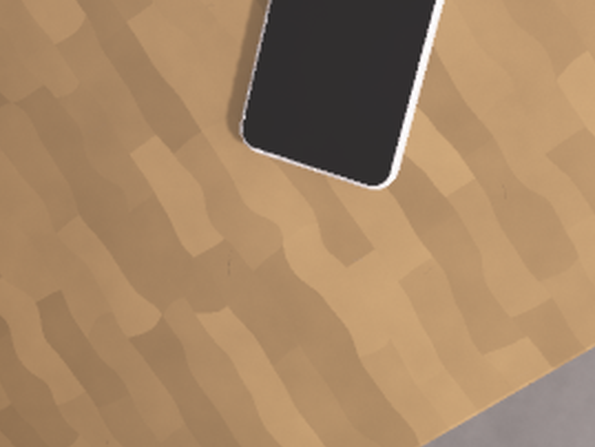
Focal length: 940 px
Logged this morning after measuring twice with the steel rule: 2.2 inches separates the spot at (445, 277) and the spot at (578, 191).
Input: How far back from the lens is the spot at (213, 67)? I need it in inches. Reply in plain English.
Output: The camera is separated from the spot at (213, 67) by 13.4 inches.
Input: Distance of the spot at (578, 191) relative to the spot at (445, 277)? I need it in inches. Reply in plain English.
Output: A string stretched from the spot at (445, 277) to the spot at (578, 191) would measure 2.2 inches.
